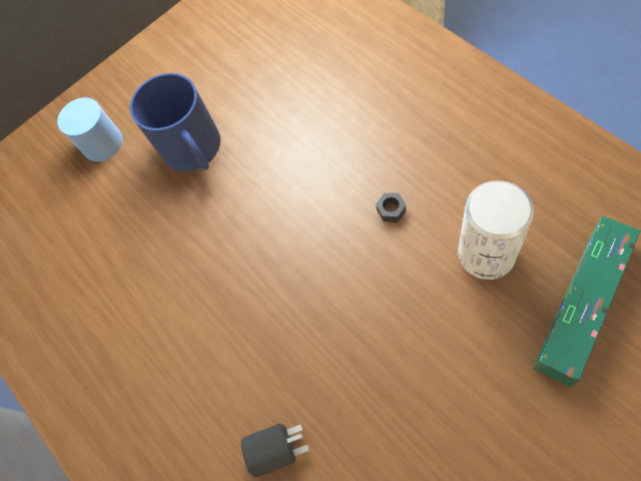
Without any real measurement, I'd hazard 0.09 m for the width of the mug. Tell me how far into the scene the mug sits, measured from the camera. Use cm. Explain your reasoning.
Real size ~ 8.2 cm
Endpoints: (151, 143), (203, 105)
Apparent size = sqrt((203 - 151)**2 + (143 - 105)**2) = 64 px
Focal length ~ 590 px
Distance from the camera = focal length * real size / apparent size = 590 * 8.2 / 64 = 75.6 cm
